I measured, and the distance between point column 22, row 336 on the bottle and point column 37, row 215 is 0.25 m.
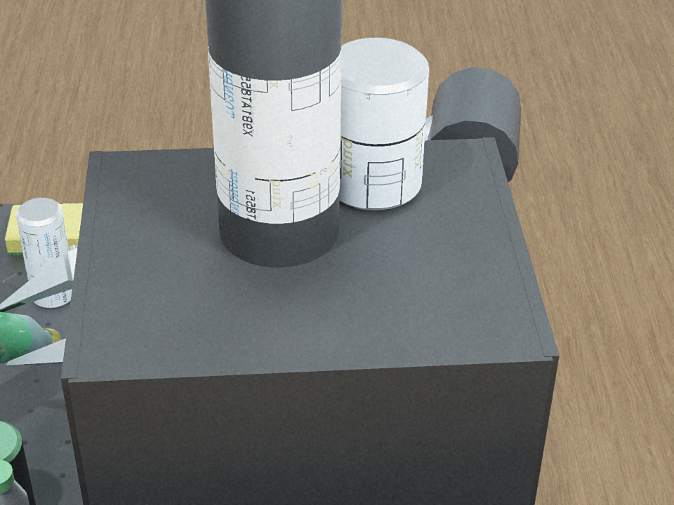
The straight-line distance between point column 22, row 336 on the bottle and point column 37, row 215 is 0.25 m.
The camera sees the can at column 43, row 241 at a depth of 1.97 m.
